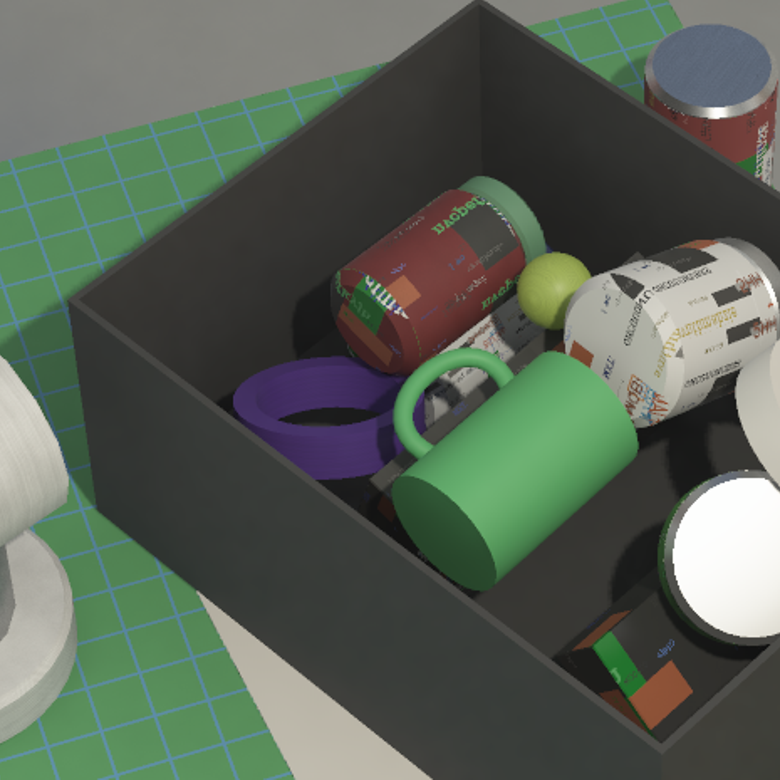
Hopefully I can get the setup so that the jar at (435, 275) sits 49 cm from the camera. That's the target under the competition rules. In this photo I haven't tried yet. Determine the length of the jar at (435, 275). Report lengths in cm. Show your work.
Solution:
Depth ≈ 194.5 cm
Opposite edges: (347, 342), (529, 208)
Size in pixels = √((529 - 347)² + (342 - 208)²) = 226 px
Focal length ≈ 3720 px
Physical size = depth · size in pixels / focal length = 194.5 · 226 / 3720 = 11.8 cm
